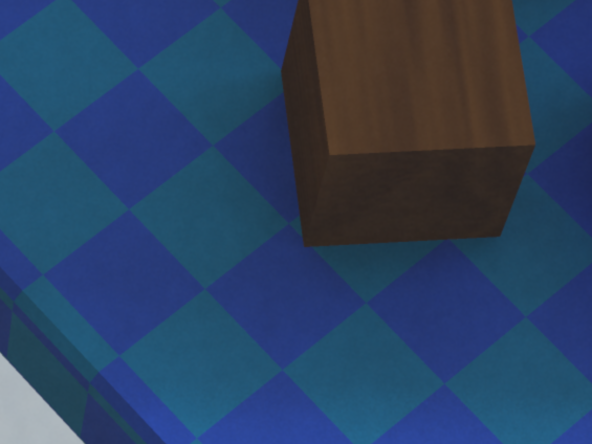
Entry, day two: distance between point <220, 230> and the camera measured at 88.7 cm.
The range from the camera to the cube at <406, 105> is 85.3 cm.
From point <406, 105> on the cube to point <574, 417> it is 8.8 cm.
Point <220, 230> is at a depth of 88.7 cm.
